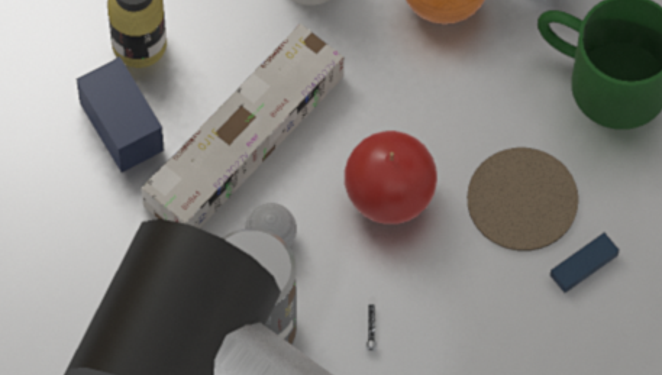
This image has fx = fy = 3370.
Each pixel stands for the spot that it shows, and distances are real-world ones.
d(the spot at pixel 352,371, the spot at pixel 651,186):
0.28 m.
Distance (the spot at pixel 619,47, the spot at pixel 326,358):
0.35 m.
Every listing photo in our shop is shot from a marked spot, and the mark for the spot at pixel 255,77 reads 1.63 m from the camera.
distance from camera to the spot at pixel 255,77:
1.63 m.
